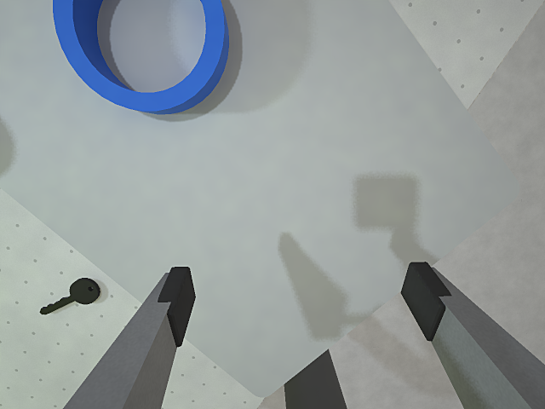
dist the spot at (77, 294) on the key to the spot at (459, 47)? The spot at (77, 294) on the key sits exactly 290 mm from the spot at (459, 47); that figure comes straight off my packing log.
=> 290 mm
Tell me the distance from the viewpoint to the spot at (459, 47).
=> 163 mm
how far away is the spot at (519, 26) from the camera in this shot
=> 162 mm
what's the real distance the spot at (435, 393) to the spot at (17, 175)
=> 1256 mm
